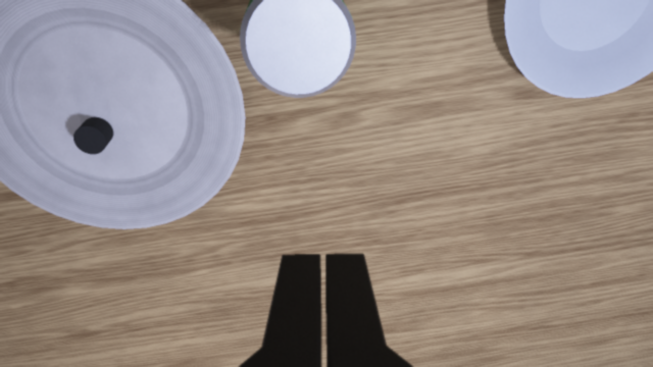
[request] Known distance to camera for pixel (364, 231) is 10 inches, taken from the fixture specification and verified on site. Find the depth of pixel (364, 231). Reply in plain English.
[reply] The distance between the lens and pixel (364, 231) is 10 inches.
